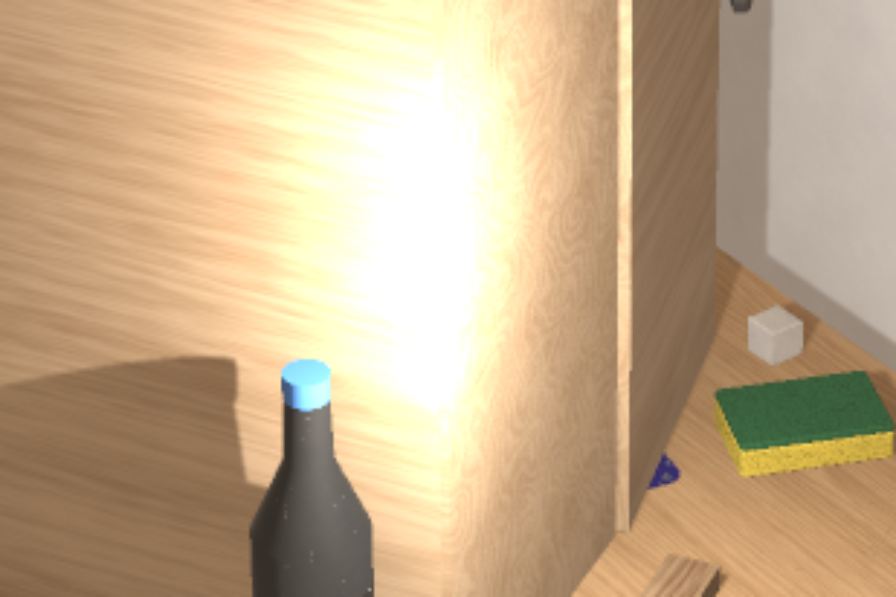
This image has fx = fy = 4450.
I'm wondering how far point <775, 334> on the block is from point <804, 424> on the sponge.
0.4 feet.

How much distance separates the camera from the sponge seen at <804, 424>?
10.2 feet.

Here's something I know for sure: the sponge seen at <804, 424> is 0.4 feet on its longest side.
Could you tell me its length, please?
0.4 feet.

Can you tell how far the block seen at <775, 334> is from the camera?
10.9 feet.

